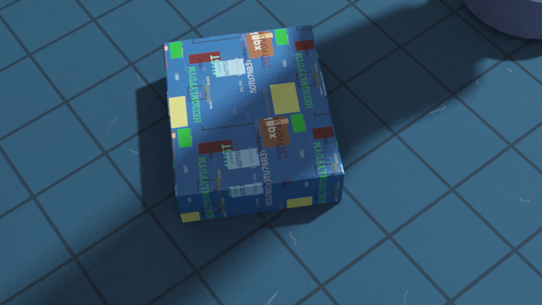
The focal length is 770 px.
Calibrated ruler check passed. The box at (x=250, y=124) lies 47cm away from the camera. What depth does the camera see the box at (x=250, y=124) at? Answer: 47cm
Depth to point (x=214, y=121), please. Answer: about 47.2cm
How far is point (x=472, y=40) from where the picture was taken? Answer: about 54.6cm
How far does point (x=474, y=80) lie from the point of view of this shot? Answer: about 52.7cm
